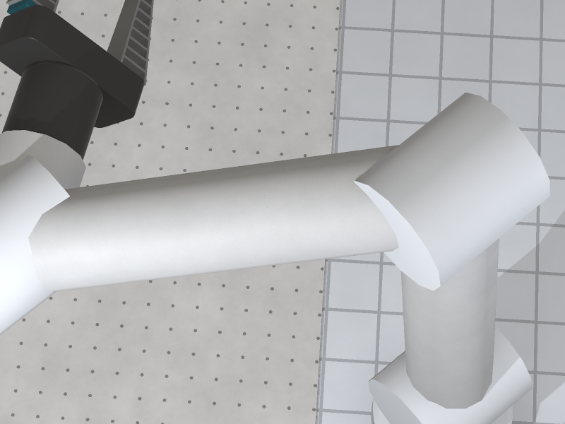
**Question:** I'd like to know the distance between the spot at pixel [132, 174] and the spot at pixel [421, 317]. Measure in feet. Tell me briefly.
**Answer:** 3 ft or so.

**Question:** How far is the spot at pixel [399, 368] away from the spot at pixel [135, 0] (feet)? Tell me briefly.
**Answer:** approx 1 ft

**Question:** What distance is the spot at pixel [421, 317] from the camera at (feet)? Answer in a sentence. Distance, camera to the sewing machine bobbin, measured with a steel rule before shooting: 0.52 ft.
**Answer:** It's 4 ft away.

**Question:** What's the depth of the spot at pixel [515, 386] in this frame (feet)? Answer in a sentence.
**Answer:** It's 5 ft away.

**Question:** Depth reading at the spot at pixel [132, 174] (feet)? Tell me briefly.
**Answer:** About 8 ft.

